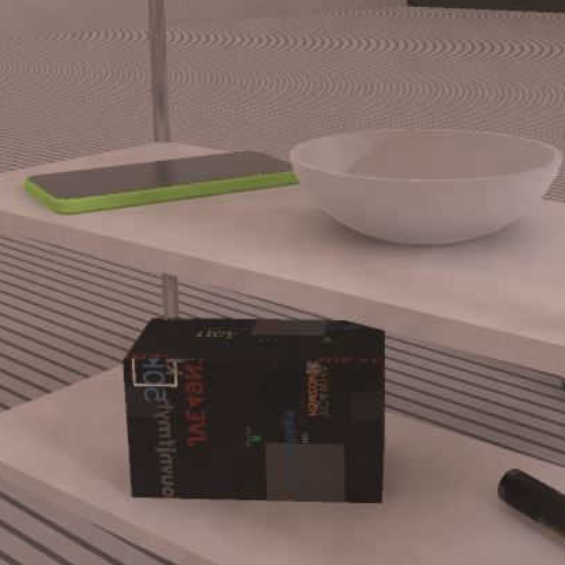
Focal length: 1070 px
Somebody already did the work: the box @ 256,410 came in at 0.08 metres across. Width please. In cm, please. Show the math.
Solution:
True span = 8.0 cm (given)
Answer: 8.0 cm
